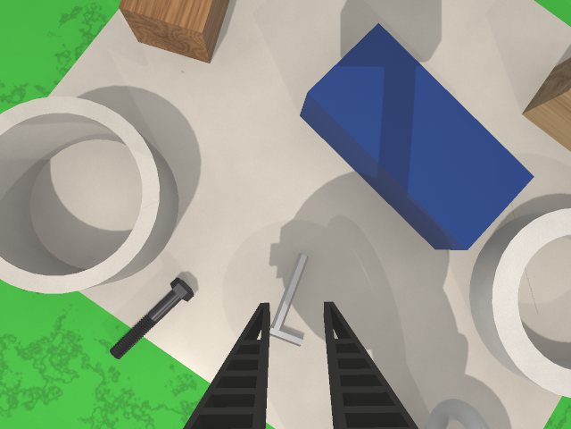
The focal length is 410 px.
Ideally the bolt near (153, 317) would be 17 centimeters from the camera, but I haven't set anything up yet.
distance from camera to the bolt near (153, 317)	22.4 centimeters
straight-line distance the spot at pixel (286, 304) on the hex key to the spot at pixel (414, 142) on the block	11.3 centimeters
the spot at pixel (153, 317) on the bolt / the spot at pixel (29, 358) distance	7.4 centimeters
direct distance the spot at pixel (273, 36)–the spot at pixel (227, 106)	5.3 centimeters
